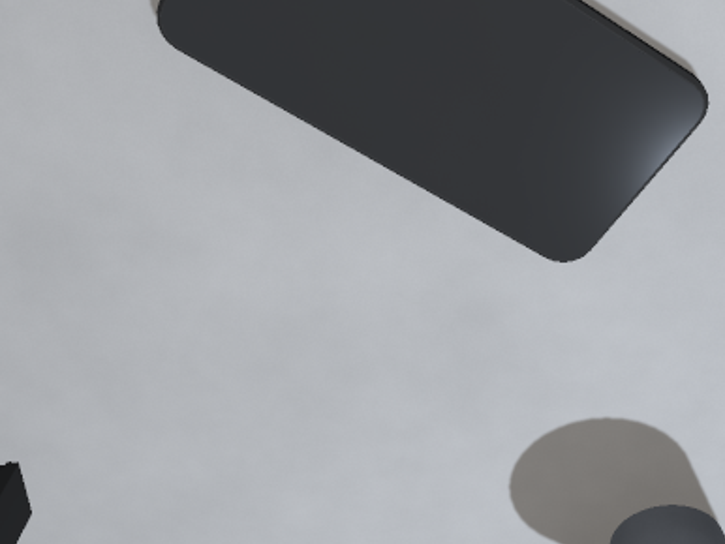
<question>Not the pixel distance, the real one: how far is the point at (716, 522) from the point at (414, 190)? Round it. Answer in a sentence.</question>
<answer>My estimate is 20 cm.</answer>
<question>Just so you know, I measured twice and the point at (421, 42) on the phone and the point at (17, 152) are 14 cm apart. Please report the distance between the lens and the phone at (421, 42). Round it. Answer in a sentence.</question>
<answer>It's 25 cm away.</answer>
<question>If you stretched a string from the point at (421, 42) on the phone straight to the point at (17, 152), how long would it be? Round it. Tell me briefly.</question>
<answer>14 cm, as you mentioned.</answer>
